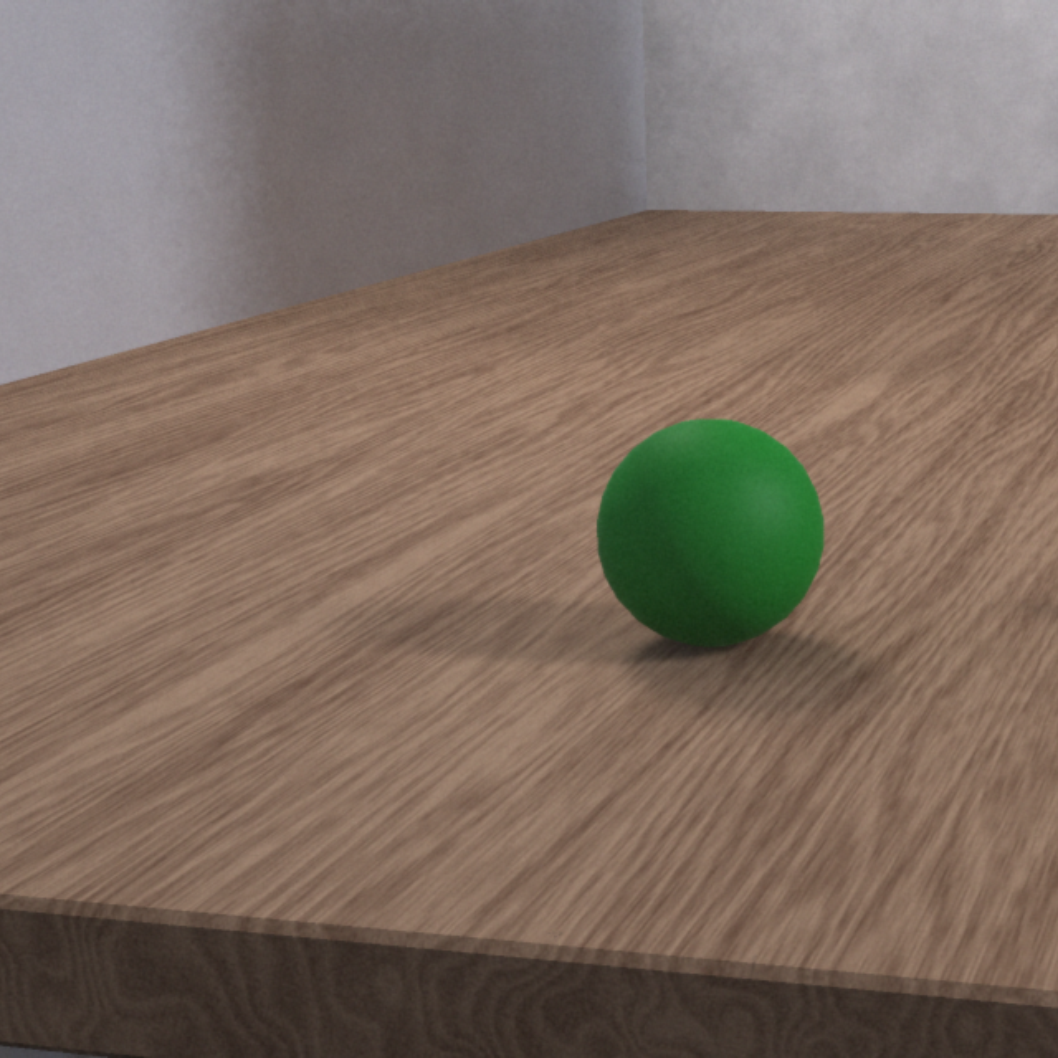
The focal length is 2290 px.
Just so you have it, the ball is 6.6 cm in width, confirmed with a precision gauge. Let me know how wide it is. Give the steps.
Real span = 6.6 cm (as stated)
Answer: 6.6 cm
